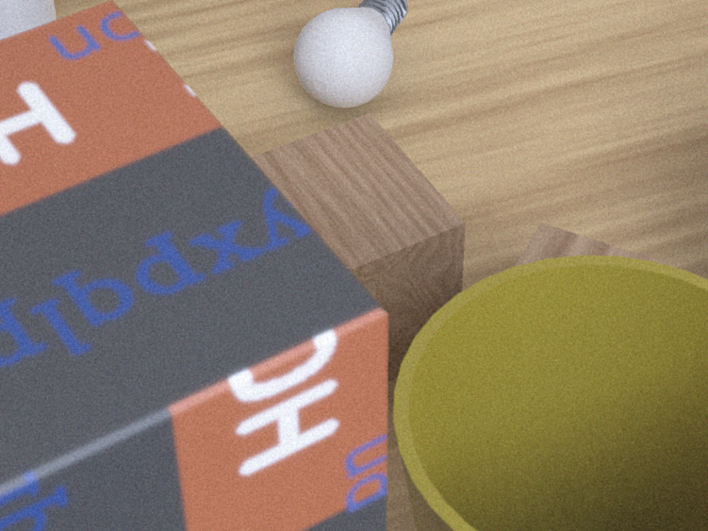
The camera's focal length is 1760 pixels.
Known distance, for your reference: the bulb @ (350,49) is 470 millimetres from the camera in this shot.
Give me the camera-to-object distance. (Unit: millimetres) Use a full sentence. Along the camera's viewing axis, the bulb @ (350,49) is 470 millimetres out.
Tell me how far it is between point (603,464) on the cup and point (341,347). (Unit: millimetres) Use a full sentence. Between point (603,464) on the cup and point (341,347), the distance is 176 millimetres.
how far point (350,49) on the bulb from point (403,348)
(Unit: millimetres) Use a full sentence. A string stretched from point (350,49) on the bulb to point (403,348) would measure 96 millimetres.
